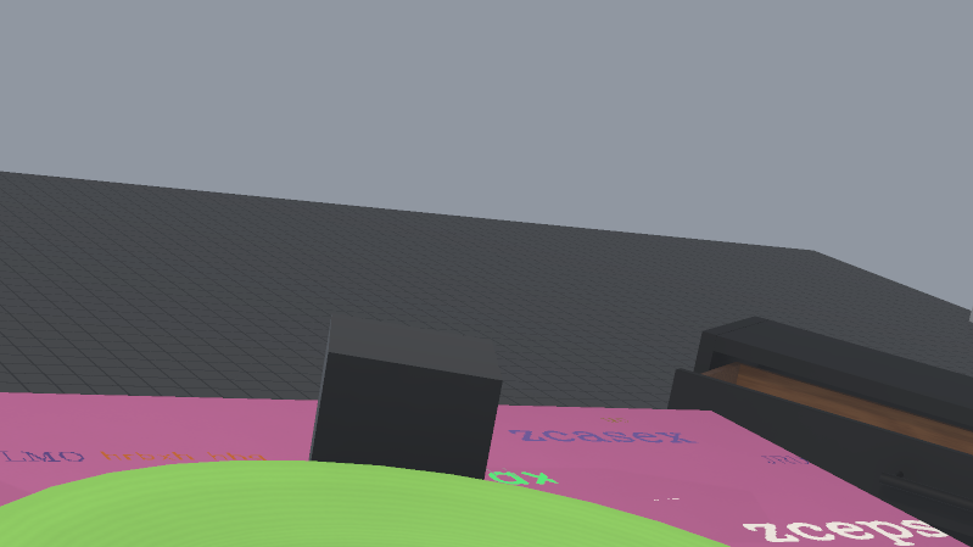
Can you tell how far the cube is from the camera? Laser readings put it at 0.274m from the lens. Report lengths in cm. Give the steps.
Distance from the camera: about 27.4 cm (as stated)
So the depth is 27.4 cm.
